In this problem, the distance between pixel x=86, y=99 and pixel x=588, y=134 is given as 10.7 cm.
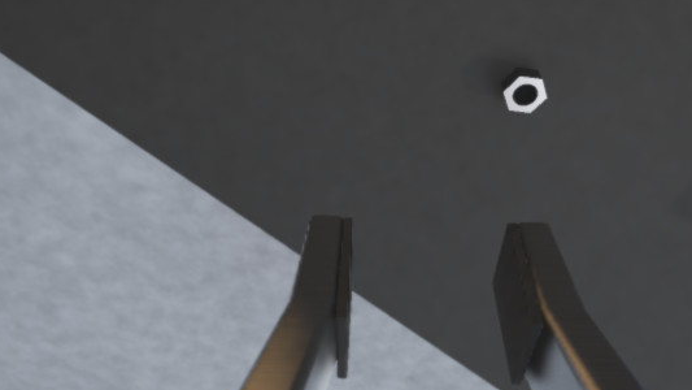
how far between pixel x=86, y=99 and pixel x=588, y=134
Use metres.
I'll go with the given 0.107 m.
